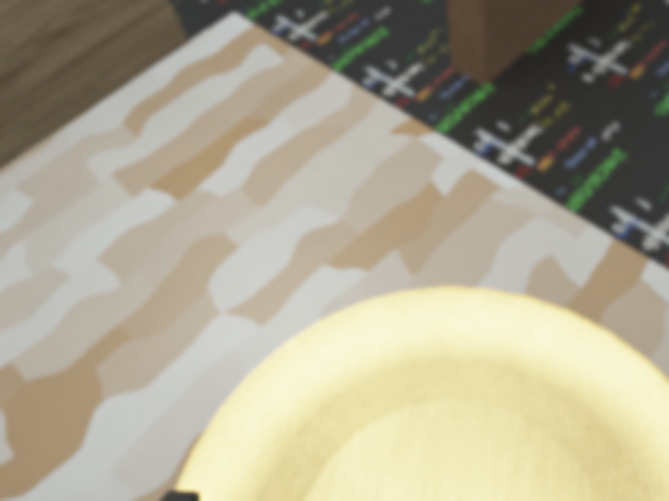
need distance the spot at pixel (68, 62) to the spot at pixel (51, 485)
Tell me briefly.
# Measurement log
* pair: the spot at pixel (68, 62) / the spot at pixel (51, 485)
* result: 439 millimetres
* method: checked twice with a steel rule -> Straight line: 439 millimetres.
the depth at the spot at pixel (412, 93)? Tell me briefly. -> Depth: 1604 millimetres.
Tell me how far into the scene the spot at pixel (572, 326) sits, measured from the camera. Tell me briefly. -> 295 millimetres.
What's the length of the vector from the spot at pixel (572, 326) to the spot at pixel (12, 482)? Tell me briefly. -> It comes to 292 millimetres.
